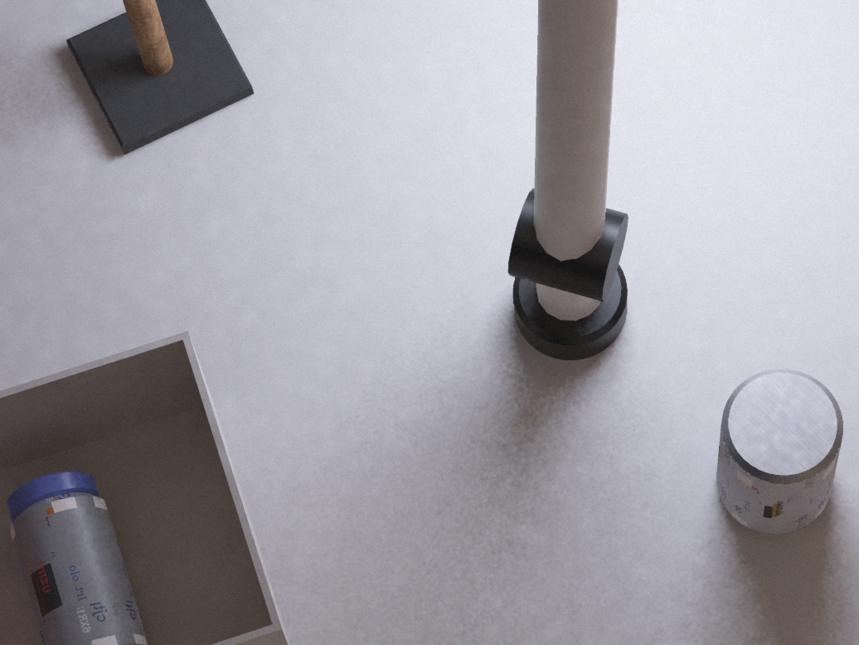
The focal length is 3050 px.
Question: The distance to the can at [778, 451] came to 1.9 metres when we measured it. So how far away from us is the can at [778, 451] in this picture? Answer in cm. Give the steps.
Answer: Depth = 190.0 cm, as given
No estimate is needed, so the answer is 190.0 cm.
